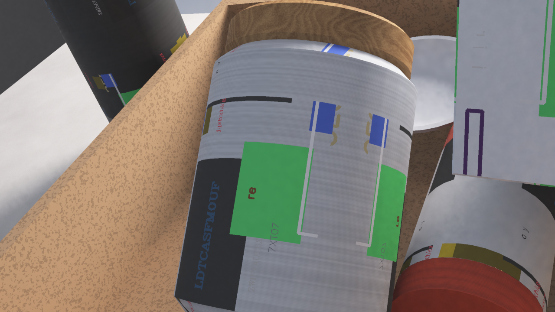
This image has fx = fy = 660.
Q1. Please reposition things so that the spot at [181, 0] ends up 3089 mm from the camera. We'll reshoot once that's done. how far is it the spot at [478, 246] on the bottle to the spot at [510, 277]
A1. 16 mm

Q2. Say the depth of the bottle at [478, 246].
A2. 245 mm

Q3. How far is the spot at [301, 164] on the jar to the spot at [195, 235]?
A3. 46 mm

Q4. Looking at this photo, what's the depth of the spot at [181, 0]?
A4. 2803 mm

